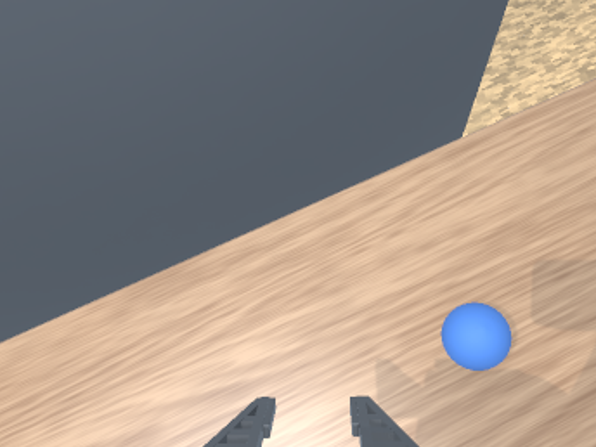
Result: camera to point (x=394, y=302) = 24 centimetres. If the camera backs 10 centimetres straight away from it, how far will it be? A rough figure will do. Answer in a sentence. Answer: That comes to 34 centimetres.
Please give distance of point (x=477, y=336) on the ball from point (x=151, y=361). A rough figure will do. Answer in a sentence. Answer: Between point (x=477, y=336) on the ball and point (x=151, y=361), the distance is 17 centimetres.
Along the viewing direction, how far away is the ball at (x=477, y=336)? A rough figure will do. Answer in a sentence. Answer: The ball at (x=477, y=336) sits 20 centimetres from the camera.
